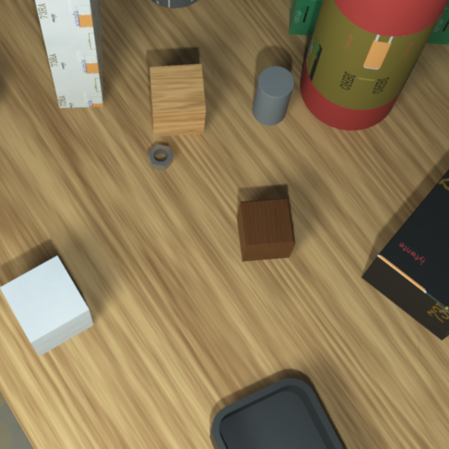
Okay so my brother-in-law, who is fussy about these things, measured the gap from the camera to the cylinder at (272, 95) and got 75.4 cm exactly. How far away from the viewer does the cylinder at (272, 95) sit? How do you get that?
Depth = 75.4 cm, as given
There's nothing to calculate: the depth is 75.4 cm.
